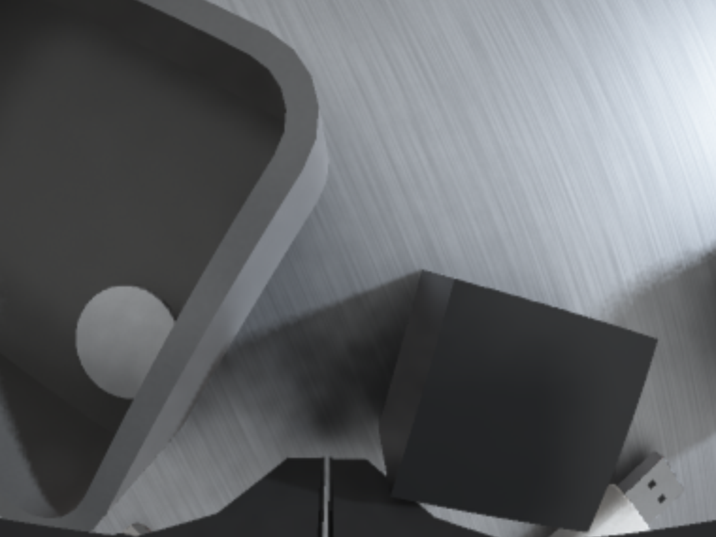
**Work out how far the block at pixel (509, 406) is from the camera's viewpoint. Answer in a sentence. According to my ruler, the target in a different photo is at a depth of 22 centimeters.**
The scene depth at the block at pixel (509, 406) is 7.5 centimeters.

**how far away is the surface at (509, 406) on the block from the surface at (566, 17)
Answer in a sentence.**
The distance from the surface at (509, 406) on the block to the surface at (566, 17) is 8.2 centimeters.

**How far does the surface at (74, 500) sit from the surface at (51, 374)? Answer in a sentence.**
In the real scene, the surface at (51, 374) and the surface at (74, 500) are separated by 3.9 centimeters, point to point.

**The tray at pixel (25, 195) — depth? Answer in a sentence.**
Relative to the camera, the tray at pixel (25, 195) sits at a depth of 10 centimeters.

